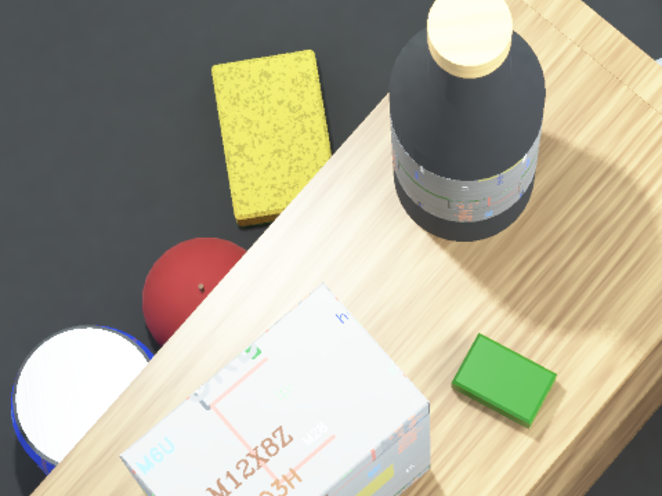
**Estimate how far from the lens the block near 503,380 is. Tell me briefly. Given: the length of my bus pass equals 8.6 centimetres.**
Somewhere near 132.6 centimetres.

